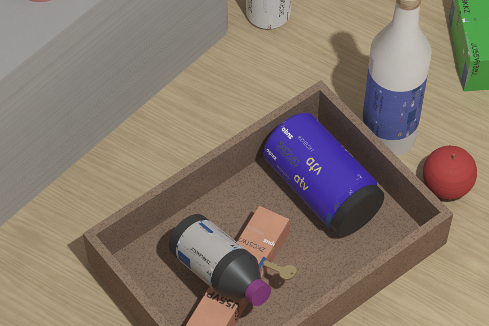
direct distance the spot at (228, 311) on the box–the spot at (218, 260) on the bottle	0.07 m.
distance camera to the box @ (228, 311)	1.77 m.
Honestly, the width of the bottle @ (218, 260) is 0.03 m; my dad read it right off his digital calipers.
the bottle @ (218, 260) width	0.03 m.
